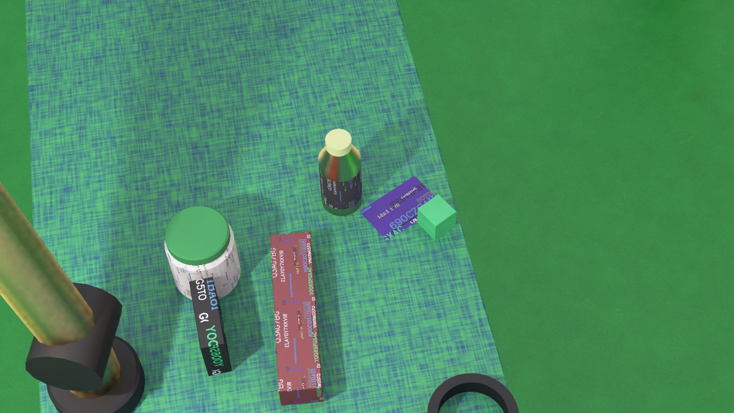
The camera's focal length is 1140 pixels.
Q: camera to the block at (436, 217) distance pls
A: 1.35 m.
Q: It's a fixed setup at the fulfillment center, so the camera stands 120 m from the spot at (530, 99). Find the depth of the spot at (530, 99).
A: 120 m can't be right. It looks like about 2.35 m.
